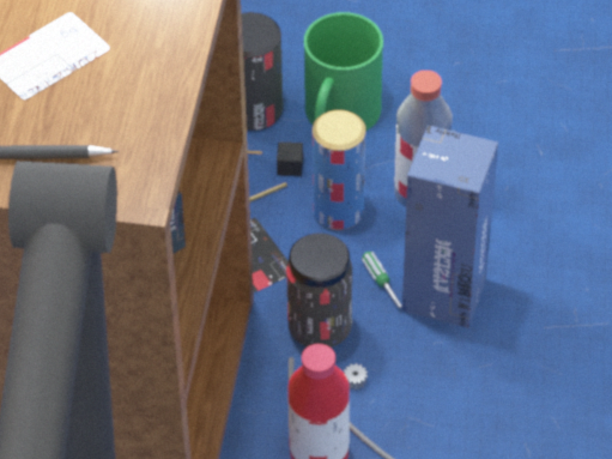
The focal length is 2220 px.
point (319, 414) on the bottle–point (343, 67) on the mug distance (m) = 0.4
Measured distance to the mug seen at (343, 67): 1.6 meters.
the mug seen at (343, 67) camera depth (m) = 1.6
